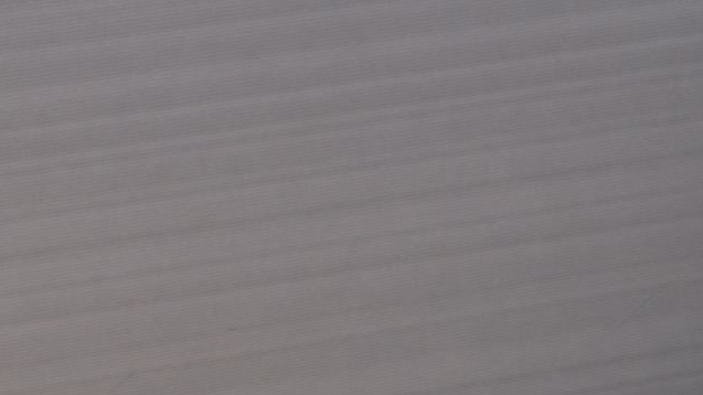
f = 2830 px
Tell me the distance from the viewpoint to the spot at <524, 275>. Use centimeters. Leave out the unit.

43.9

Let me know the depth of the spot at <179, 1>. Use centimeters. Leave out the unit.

40.3

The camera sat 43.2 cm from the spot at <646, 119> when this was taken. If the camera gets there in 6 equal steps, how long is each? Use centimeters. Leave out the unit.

7.2

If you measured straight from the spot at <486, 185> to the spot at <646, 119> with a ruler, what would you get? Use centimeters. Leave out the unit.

2.7

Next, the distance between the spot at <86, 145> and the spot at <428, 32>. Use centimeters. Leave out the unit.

5.2

